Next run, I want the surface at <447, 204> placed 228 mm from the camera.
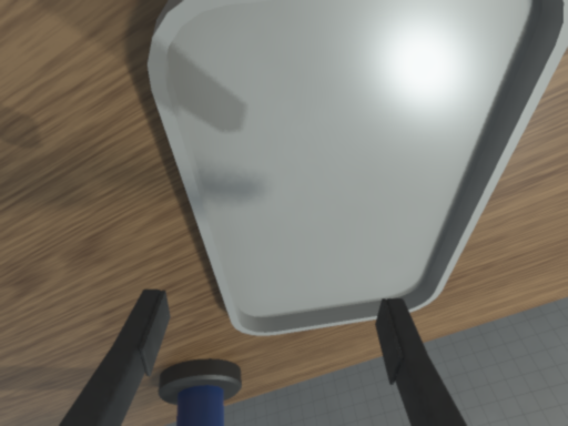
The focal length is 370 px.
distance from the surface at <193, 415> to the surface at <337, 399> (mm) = 375
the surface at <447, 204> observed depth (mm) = 251
